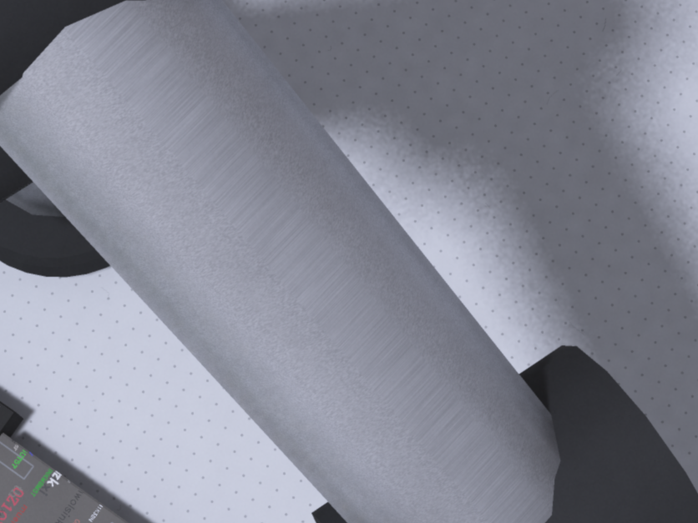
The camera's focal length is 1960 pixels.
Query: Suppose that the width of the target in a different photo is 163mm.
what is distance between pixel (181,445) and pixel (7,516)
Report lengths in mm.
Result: 99mm
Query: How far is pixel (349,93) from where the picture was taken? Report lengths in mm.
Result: 1075mm
